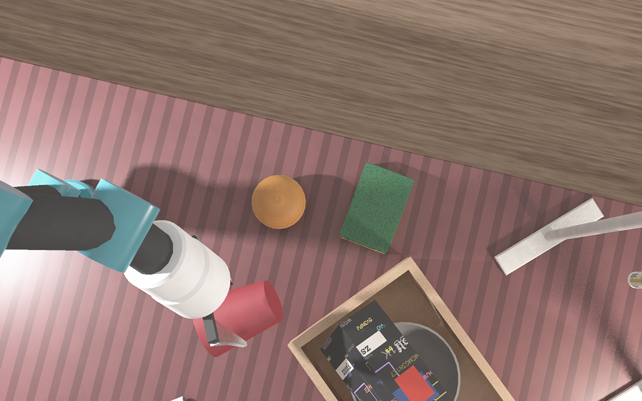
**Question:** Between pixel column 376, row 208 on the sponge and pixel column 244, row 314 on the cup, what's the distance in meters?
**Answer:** roughly 0.28 m

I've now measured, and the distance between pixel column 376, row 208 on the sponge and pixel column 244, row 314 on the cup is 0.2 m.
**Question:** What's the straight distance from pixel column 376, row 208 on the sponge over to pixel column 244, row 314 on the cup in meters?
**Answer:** 0.2 m

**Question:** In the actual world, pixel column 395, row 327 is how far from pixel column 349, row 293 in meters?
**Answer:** roughly 0.12 m

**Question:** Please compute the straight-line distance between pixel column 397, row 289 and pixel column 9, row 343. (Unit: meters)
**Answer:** roughly 0.4 m

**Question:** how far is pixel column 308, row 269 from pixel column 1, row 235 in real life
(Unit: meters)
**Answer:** roughly 0.43 m

